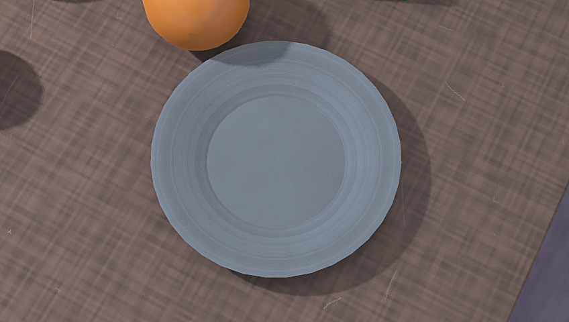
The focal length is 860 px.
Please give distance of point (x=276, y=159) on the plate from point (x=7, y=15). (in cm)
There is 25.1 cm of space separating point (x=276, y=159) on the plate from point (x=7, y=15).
25.1 cm, going by the figure you gave.
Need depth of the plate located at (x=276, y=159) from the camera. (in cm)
The depth is 65.1 cm.
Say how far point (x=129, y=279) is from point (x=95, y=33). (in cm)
Straight line: 20.3 cm.
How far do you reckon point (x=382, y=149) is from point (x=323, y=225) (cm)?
I get 7.2 cm.
